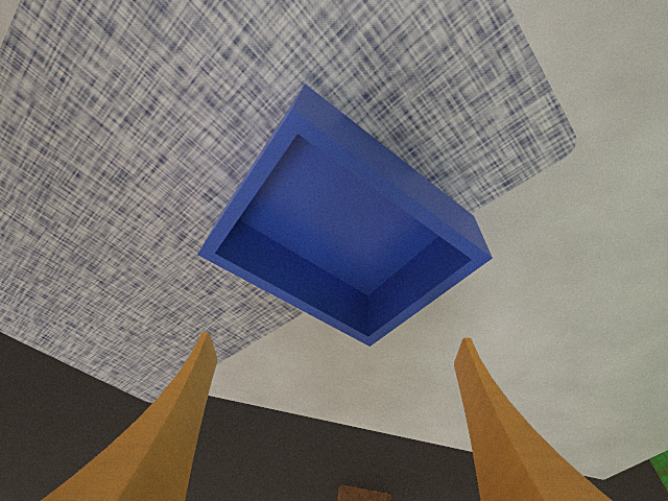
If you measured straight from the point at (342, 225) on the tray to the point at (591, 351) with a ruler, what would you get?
The distance is about 22.4 cm.
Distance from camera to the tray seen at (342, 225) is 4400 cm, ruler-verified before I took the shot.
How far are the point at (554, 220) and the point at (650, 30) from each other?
Around 9.5 cm, point to point.
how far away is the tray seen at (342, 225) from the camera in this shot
I think there's been a mix-up: it looks like 21.7 cm, not 4400 cm.
